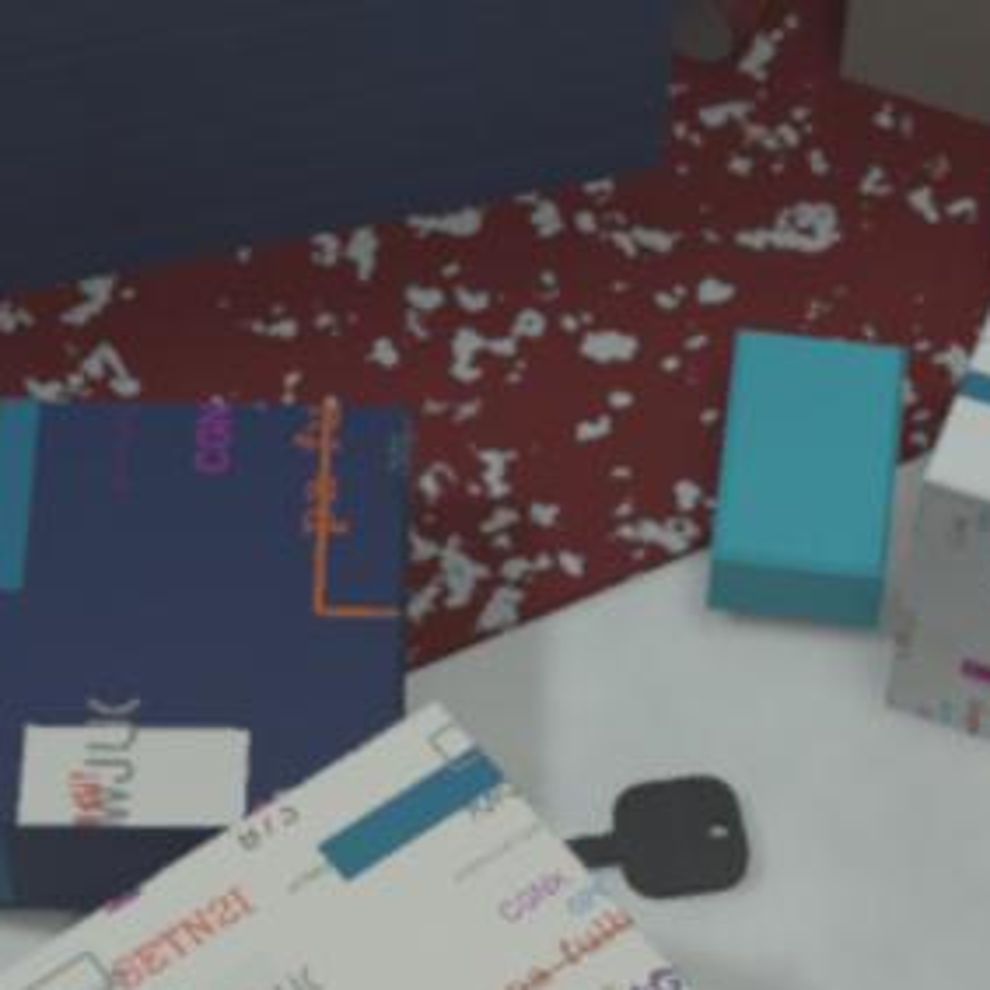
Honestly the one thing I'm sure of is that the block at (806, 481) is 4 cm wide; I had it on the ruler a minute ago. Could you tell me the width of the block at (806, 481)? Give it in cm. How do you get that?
Real span ≈ 4.0 cm, as given
No estimate is needed, so the answer is 4.0 cm.
